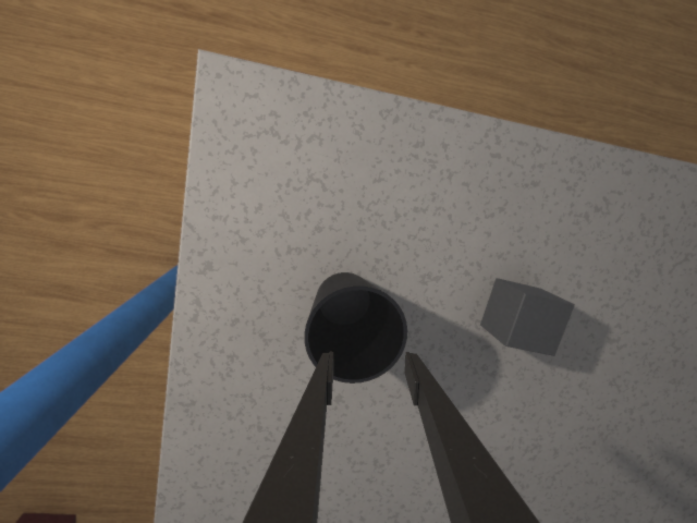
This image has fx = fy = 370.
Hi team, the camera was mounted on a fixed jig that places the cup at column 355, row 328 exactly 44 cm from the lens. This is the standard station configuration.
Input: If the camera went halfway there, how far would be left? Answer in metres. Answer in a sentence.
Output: That comes to 0.22 meters.
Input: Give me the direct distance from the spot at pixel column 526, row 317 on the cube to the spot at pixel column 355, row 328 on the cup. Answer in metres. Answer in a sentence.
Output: It comes to 0.191 meters.
